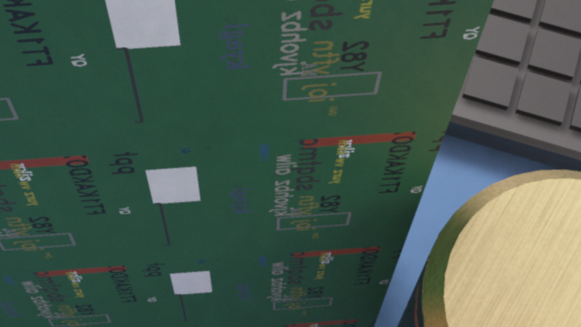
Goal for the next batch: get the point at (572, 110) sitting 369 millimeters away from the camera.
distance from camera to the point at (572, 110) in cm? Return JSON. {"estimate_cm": 36.4}
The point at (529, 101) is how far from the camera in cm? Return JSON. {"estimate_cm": 36.1}
